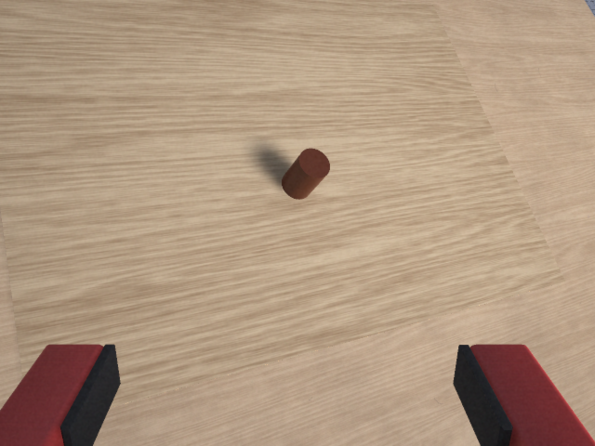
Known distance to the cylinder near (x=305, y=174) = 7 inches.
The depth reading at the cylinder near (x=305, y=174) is 7 inches.
